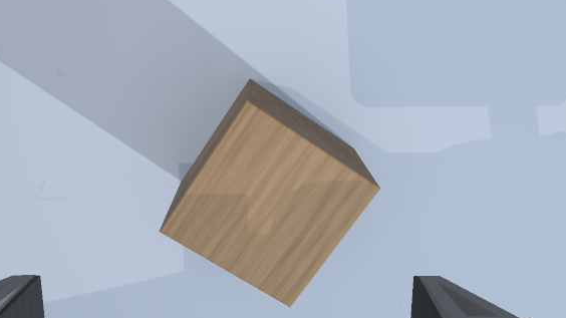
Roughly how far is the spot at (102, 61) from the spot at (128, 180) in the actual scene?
1.7 in

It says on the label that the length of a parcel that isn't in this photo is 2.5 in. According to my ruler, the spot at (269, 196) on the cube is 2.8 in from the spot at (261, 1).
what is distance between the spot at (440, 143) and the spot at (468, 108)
0.6 in

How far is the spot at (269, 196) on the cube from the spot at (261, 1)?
2.8 in

